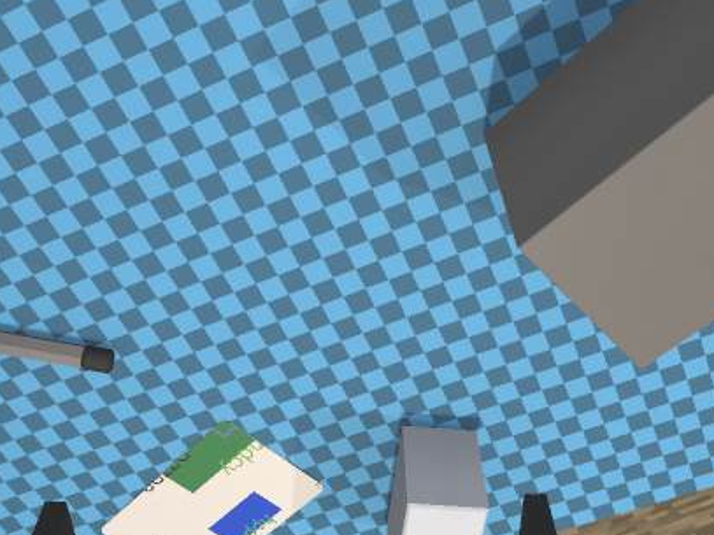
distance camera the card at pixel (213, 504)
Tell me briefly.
About 37.3 cm from the camera.
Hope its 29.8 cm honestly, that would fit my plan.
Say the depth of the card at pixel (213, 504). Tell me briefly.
Around 37.3 cm.
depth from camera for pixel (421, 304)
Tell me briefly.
Maybe 32.3 cm.
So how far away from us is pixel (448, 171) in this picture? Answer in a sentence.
It's 29.7 cm away.
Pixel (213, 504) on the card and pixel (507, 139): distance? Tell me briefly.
Close to 20 cm.
